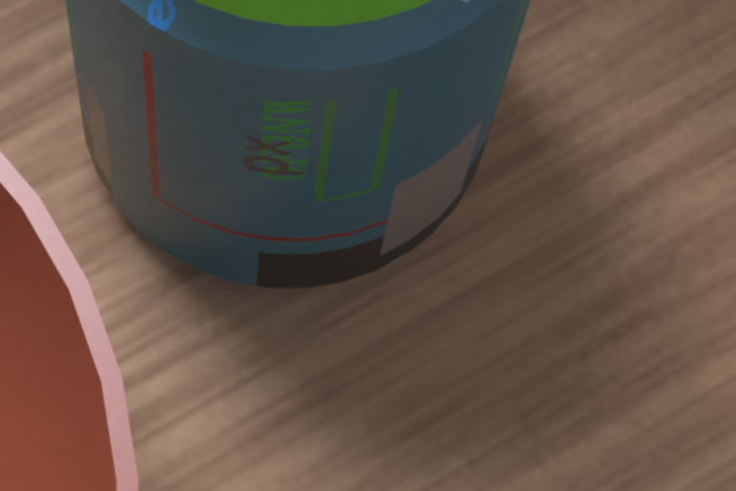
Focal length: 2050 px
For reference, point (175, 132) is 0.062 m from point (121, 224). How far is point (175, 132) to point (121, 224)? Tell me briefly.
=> According to the information above, 0.062 m.
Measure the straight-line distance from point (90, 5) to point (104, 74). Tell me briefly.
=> Straight line: 0.02 m.
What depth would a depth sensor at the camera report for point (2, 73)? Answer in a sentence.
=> The camera is 0.367 m from point (2, 73).
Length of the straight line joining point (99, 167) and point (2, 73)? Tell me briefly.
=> 0.032 m
